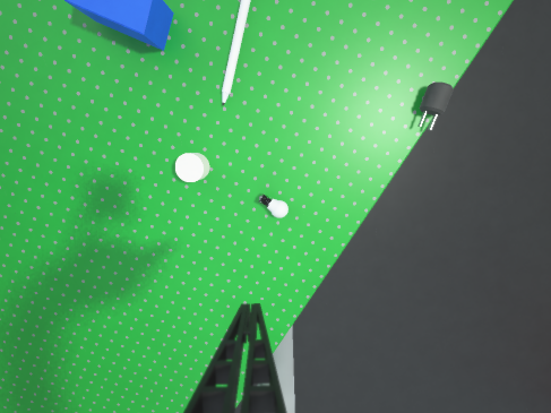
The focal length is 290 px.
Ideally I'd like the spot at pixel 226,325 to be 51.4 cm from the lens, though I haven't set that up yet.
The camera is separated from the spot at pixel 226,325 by 43 cm.
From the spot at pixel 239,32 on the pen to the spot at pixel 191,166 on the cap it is 16 cm.
